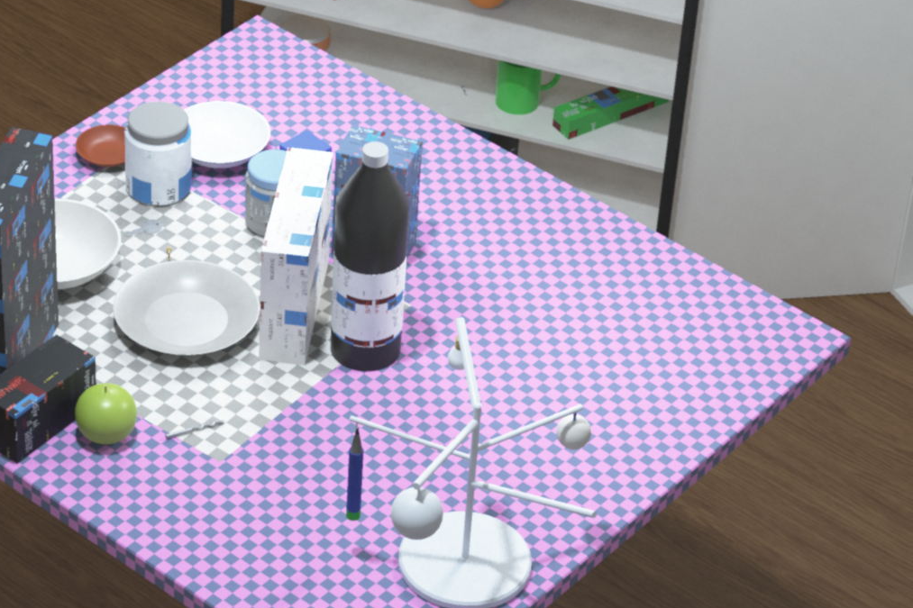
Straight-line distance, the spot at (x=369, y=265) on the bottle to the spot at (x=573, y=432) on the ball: 1.2 feet.
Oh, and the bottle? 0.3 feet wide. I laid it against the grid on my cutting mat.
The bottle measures 0.3 feet across.
